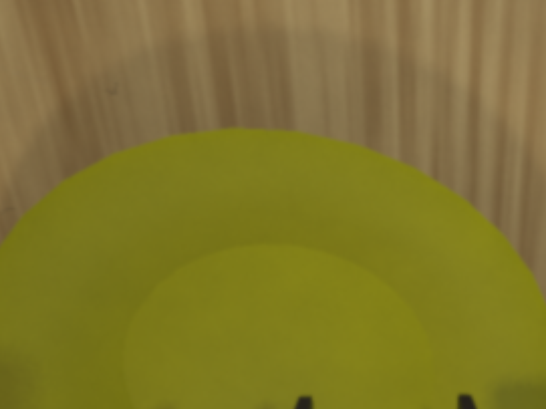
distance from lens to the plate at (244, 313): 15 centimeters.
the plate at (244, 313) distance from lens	15 centimeters
